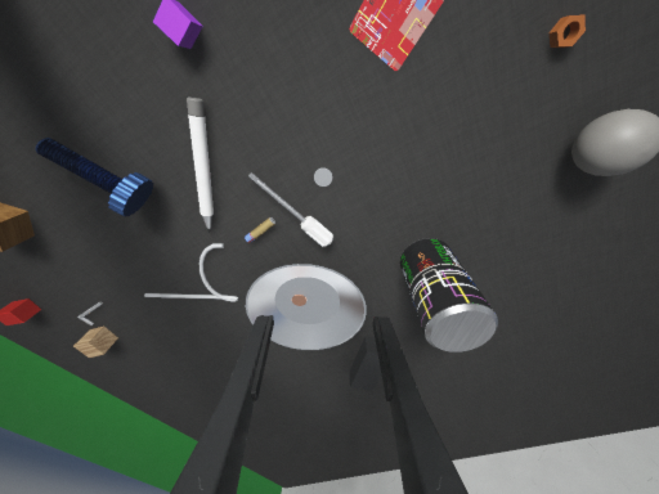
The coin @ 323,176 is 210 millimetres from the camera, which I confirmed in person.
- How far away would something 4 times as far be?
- 840 millimetres.
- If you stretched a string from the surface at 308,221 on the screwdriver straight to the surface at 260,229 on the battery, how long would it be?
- Approx. 46 millimetres.
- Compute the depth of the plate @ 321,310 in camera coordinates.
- Approx. 292 millimetres.
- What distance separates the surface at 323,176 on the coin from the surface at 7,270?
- Approx. 359 millimetres.
